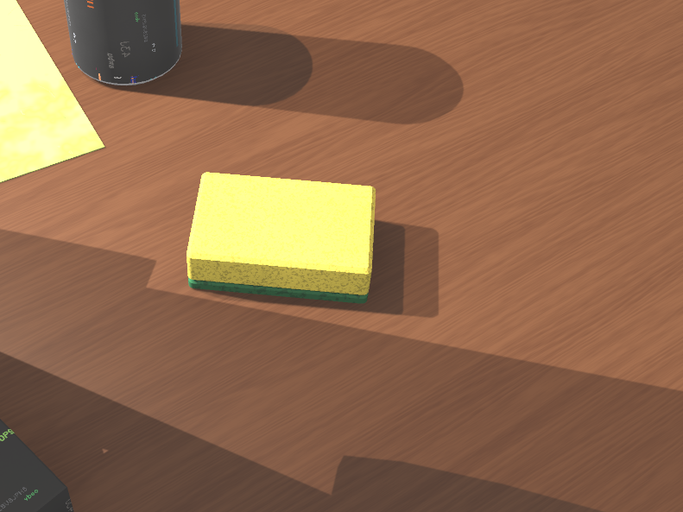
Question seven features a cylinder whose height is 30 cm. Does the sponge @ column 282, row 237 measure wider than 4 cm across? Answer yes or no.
Yes.

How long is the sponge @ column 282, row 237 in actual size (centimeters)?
9

